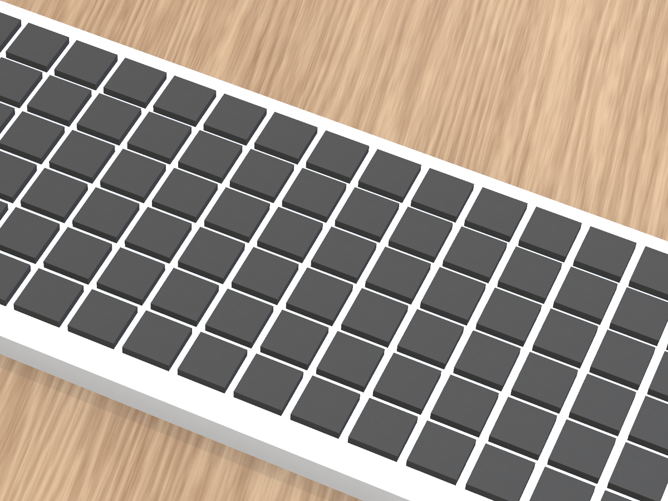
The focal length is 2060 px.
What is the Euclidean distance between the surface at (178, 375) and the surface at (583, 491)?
~12.8 centimetres
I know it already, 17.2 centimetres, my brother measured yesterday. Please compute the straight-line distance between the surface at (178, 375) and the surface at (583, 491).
17.2 centimetres
